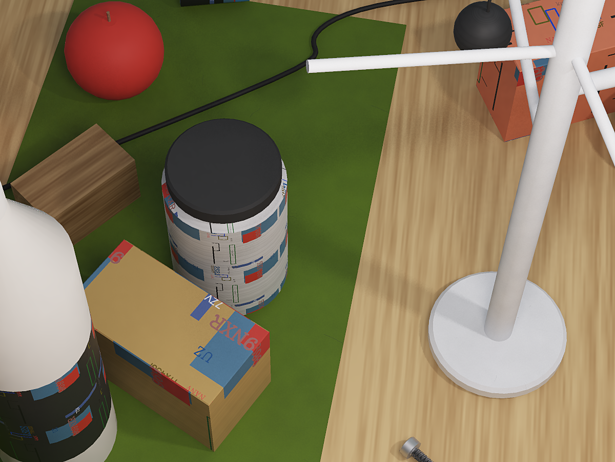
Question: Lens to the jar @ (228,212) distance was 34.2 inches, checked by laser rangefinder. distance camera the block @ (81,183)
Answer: The depth is 38.7 inches.

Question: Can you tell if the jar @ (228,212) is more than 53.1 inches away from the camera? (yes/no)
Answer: No.

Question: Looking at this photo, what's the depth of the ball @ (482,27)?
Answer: It's 33.7 inches away.

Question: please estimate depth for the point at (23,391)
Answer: Depth: 31.2 inches.

